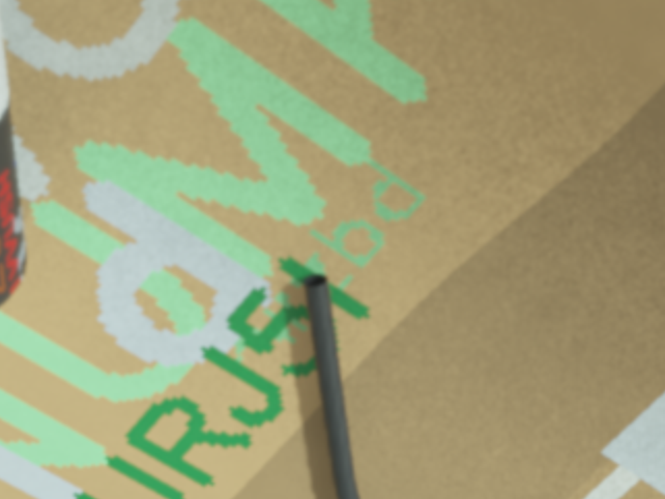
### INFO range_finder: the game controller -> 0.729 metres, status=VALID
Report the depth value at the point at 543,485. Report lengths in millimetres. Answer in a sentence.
The camera depth at the point at 543,485 is 164 mm.

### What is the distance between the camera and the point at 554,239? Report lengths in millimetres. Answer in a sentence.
Seen from the camera, the point at 554,239 lies at a depth of 145 mm.

